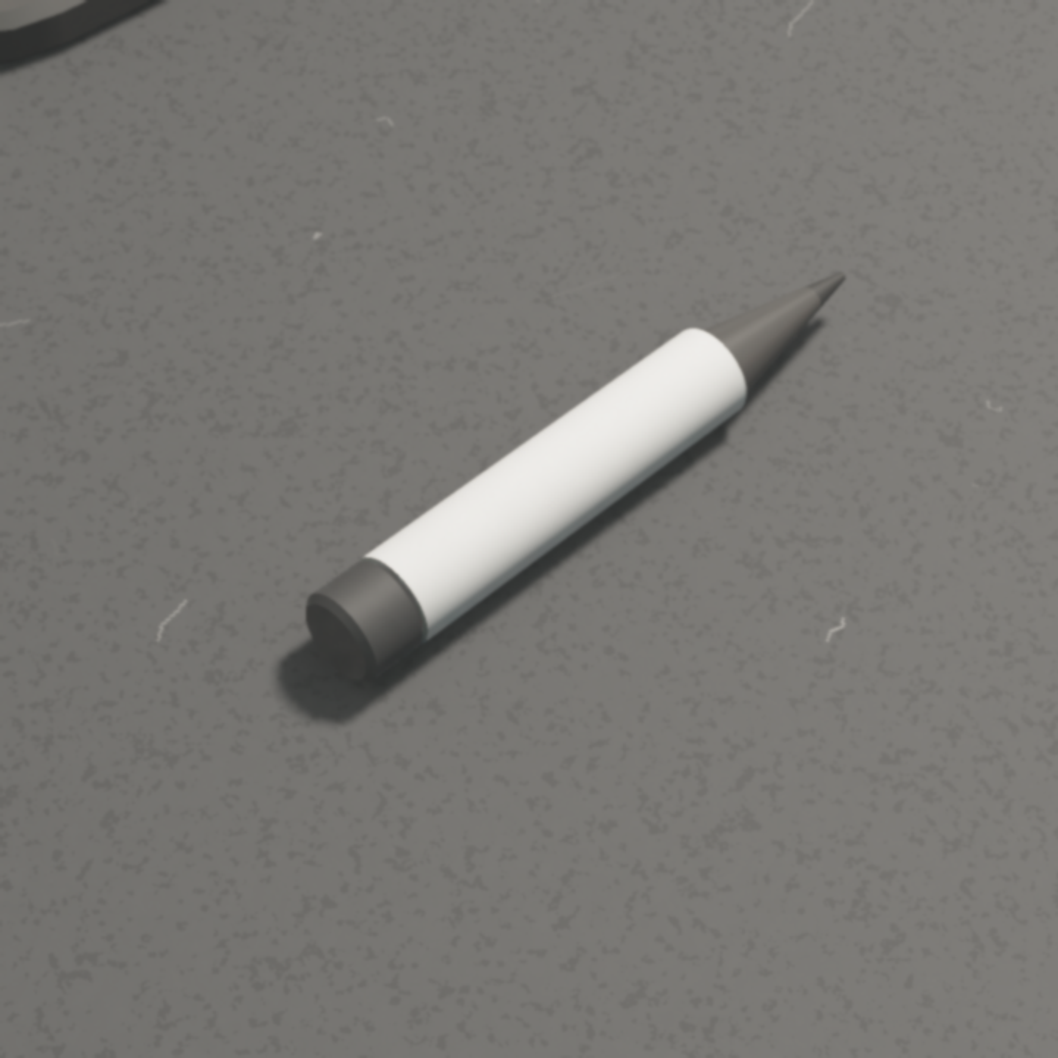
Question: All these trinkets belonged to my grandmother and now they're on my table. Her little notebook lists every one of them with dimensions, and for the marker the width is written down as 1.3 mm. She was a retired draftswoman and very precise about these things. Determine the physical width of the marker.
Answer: That 1.3 mm doesn't fit this picture. I'd estimate 1.3 centimeters.

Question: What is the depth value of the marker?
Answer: The camera is 36.5 centimeters from the marker.

